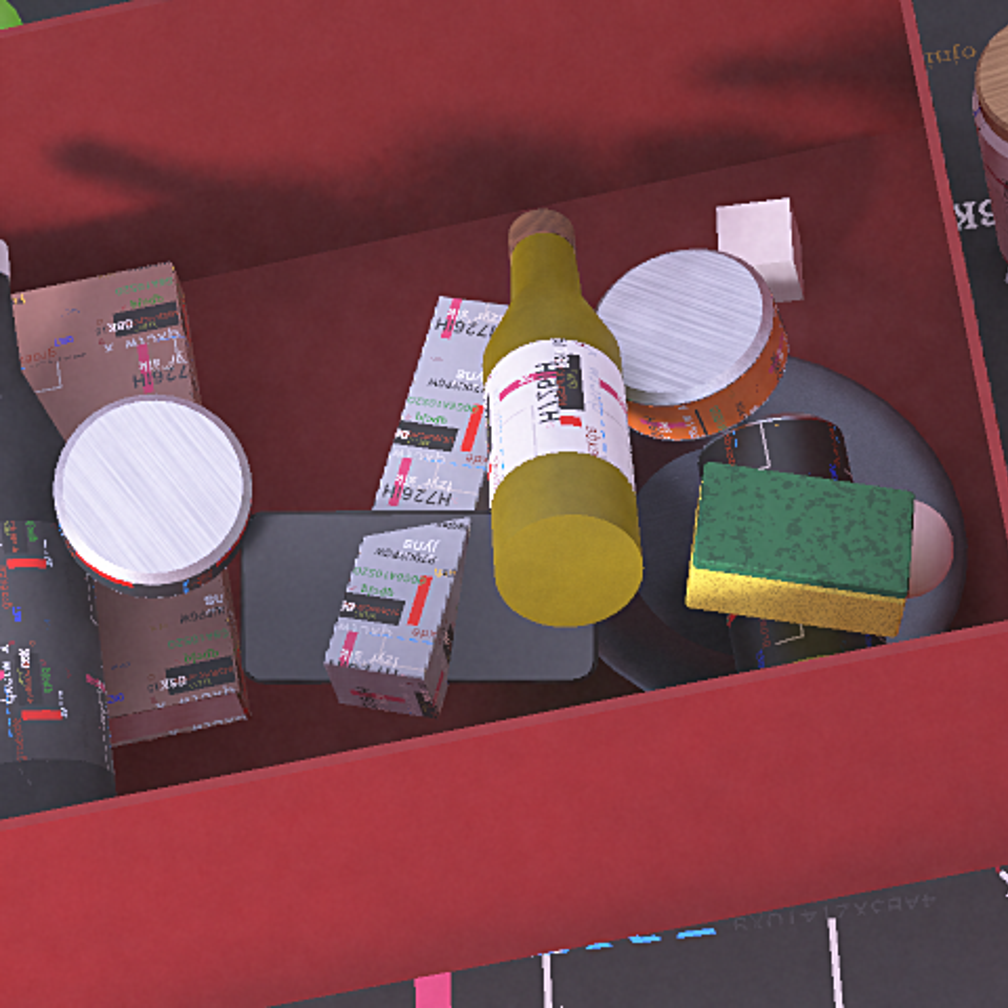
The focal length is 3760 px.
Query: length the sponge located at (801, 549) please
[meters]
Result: ~0.09 m
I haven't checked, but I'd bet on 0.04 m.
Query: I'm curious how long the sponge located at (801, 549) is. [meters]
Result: ~0.09 m
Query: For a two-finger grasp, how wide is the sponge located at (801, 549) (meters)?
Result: ~0.06 m
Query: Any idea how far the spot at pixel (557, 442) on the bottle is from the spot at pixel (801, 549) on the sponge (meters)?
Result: ~0.11 m
